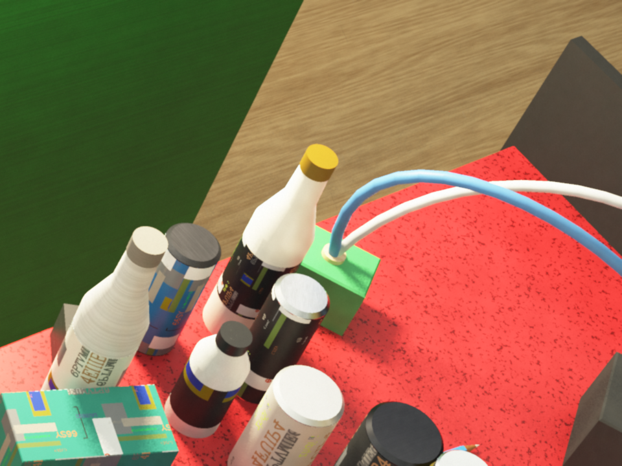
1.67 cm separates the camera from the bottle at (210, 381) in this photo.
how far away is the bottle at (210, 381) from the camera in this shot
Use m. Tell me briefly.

That 1.67 cm doesn't fit this picture. I'd estimate 1.67 meters.

